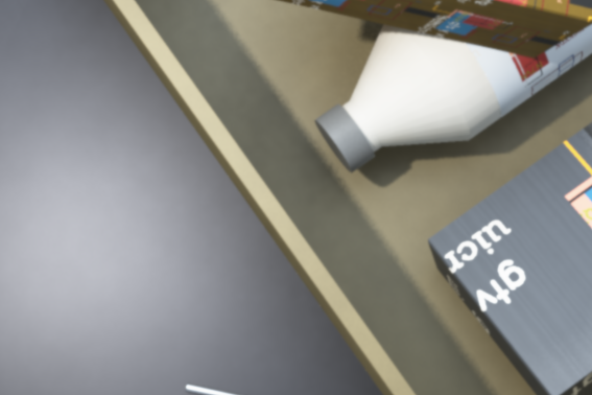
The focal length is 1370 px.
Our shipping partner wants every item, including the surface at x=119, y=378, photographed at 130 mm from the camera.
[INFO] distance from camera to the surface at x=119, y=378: 660 mm
